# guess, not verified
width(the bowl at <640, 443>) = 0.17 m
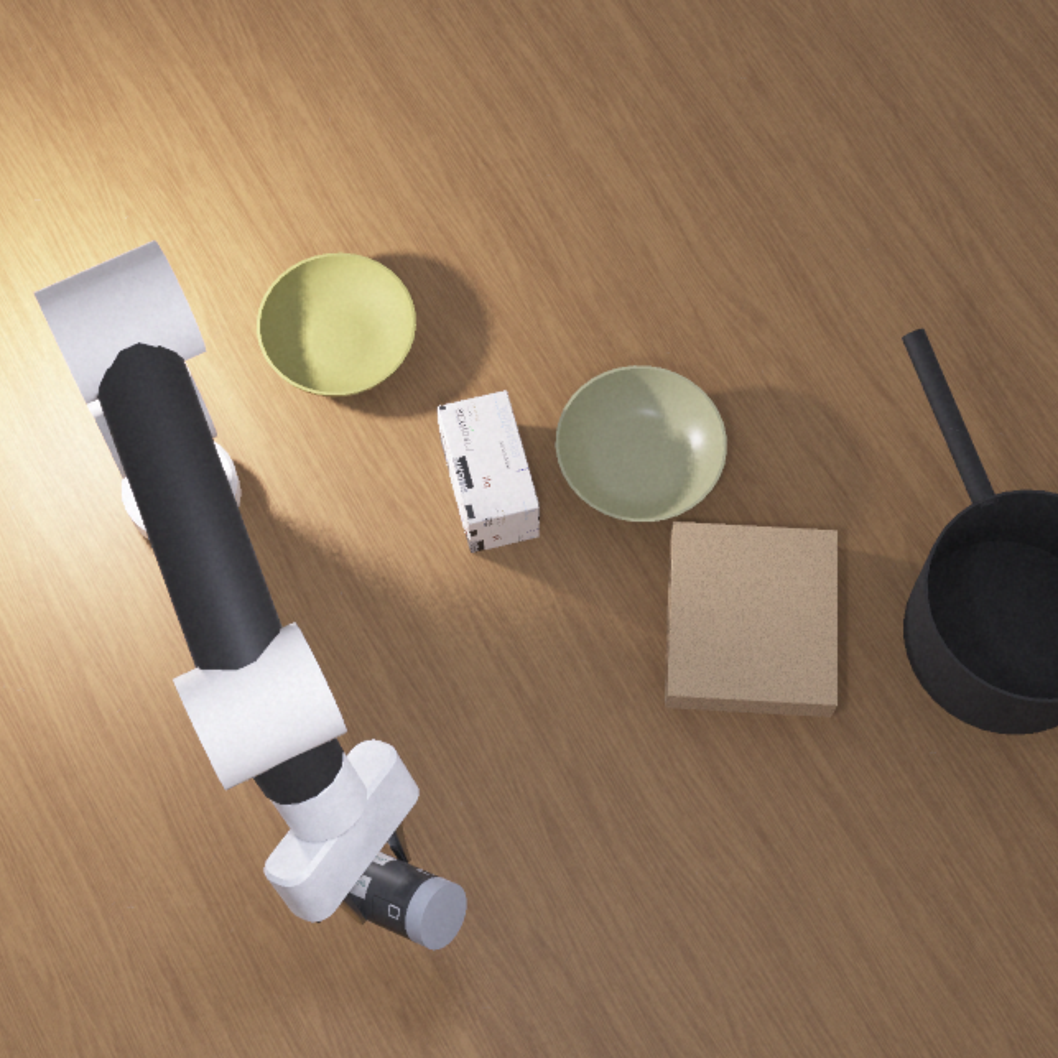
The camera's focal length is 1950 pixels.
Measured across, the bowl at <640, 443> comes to 0.16 m.
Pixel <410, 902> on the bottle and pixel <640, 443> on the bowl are 0.63 m apart.
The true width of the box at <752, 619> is 0.15 m.
